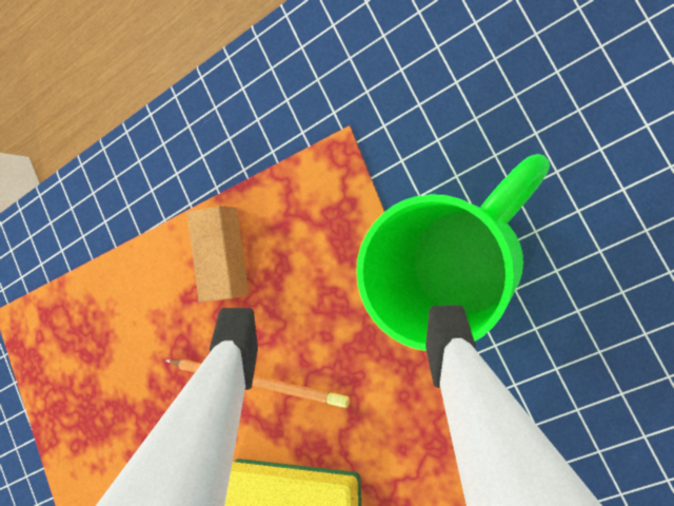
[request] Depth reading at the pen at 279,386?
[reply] 377 mm
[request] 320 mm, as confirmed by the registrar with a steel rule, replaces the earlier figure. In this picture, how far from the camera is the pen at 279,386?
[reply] 320 mm
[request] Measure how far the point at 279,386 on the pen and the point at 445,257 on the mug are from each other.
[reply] 122 mm
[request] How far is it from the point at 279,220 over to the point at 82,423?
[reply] 206 mm
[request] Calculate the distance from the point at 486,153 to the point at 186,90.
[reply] 189 mm
